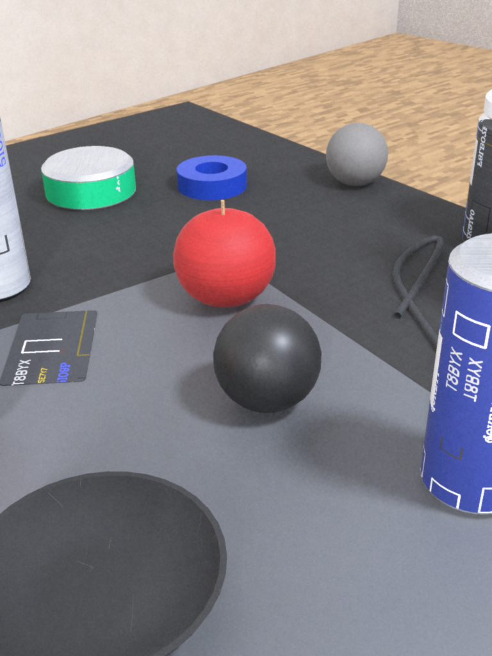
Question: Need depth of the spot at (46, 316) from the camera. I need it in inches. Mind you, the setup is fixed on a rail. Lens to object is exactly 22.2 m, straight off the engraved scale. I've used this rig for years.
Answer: About 22.2 inches, going by the photo. Is 22.2 m a typo?

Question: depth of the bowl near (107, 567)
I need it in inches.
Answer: 14.5 inches, roughly.

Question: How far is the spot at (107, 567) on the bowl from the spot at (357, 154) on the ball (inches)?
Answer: About 18.8 inches apart.

